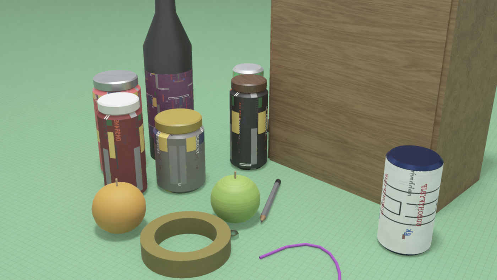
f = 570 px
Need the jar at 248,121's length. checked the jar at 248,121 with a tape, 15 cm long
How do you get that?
Physical size = 15.0 cm (given)
There's nothing to calculate: the length is 15.0 cm.
